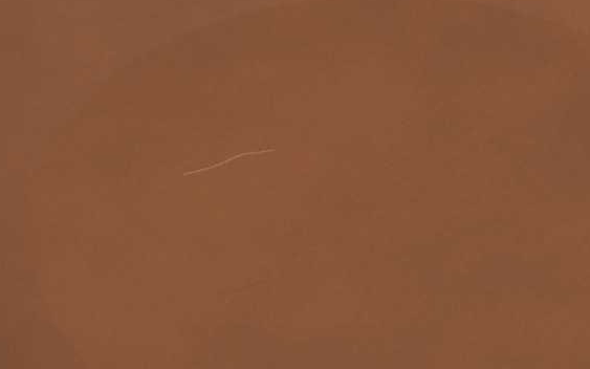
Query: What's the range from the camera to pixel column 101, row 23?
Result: Estimated at 913 mm.
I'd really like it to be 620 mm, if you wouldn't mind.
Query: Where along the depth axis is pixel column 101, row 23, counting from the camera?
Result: 913 mm or so.
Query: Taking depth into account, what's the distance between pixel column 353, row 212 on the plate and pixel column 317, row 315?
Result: About 25 mm, straight-line.
